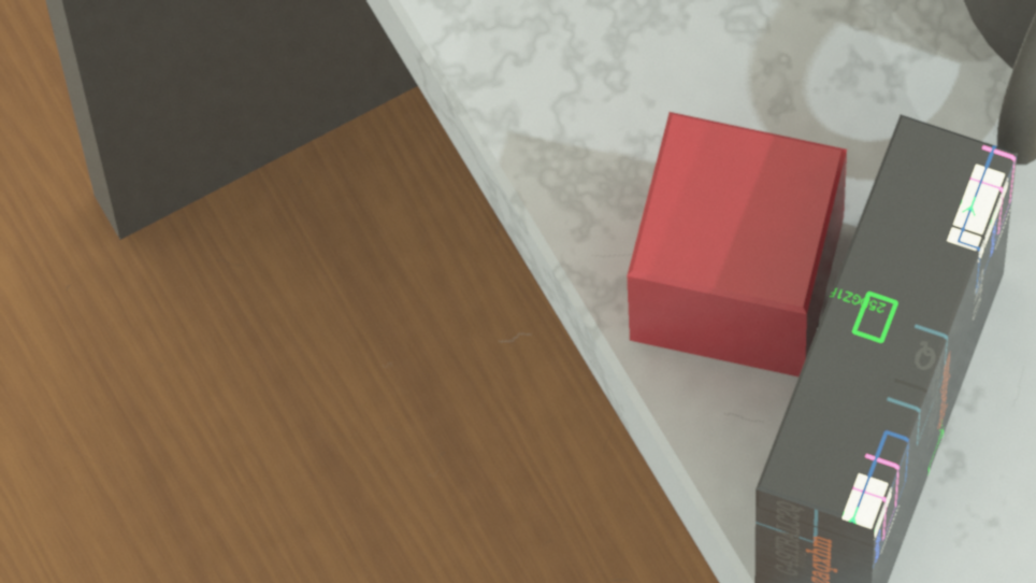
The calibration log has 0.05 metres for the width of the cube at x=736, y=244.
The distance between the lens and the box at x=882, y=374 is 1.44 metres.
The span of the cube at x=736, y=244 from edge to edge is 0.05 metres.
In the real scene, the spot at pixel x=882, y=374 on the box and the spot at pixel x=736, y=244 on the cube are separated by 0.07 metres, point to point.
